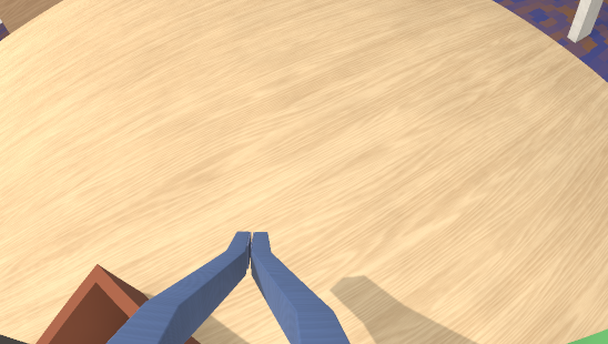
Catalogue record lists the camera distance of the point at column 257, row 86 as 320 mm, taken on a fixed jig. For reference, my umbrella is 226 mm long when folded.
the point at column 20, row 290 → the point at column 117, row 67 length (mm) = 291
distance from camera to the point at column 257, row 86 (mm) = 320
